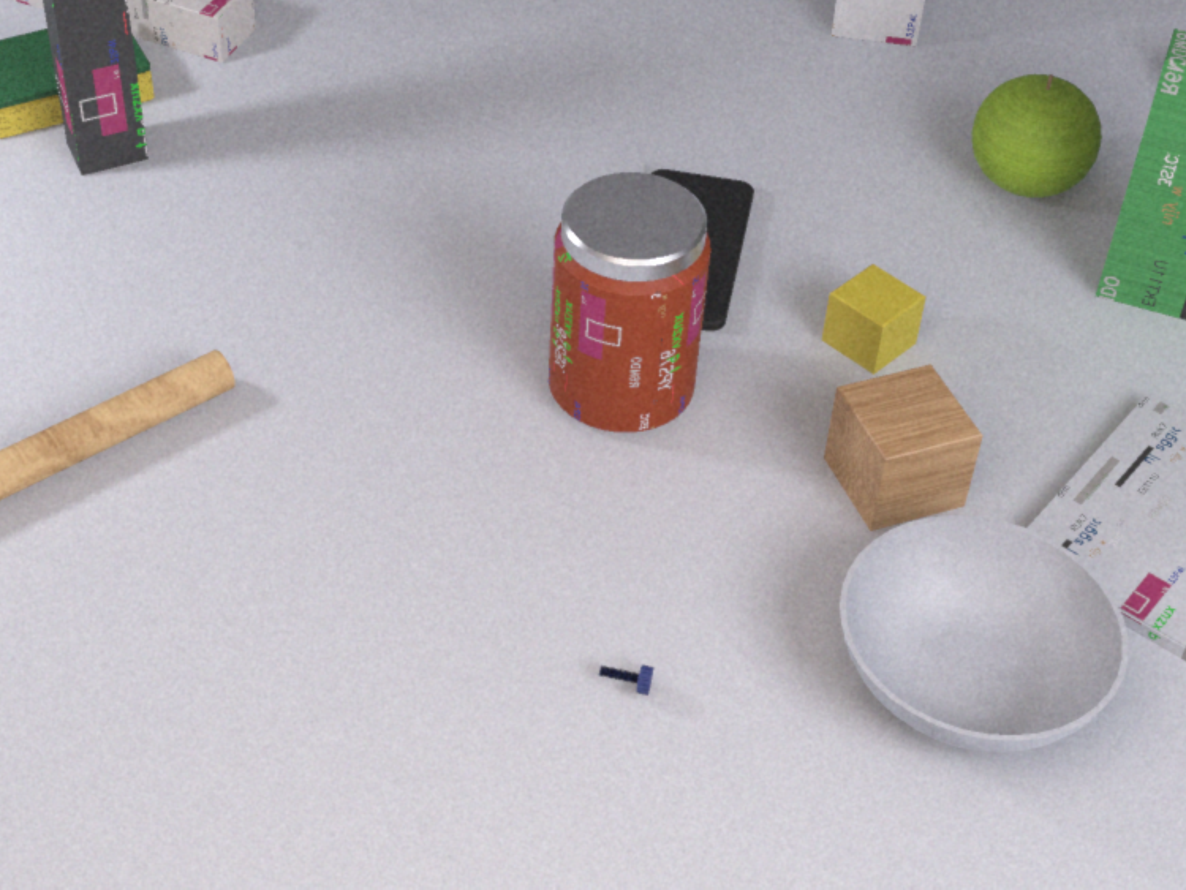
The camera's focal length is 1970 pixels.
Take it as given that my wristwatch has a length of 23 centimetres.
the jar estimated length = 14.6 centimetres
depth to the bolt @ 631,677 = 98.4 centimetres
